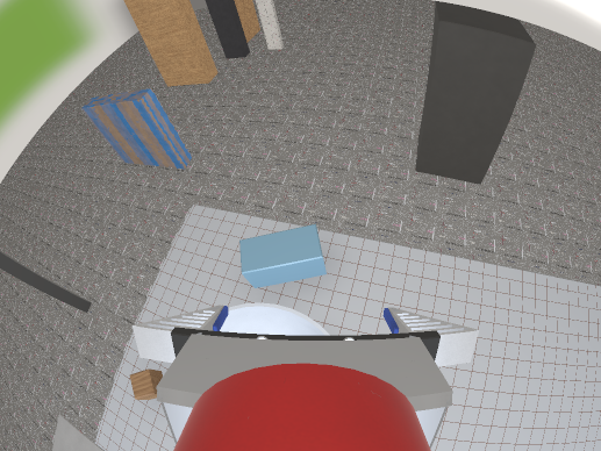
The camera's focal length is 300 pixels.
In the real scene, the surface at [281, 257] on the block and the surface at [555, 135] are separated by 88.5 inches, point to point.
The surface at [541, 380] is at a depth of 8.1 inches.
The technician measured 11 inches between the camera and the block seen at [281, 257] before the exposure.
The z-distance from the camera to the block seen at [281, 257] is 11 inches.
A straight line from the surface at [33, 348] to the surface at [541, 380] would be 93.9 inches long.
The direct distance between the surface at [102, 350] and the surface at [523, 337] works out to 68 inches.
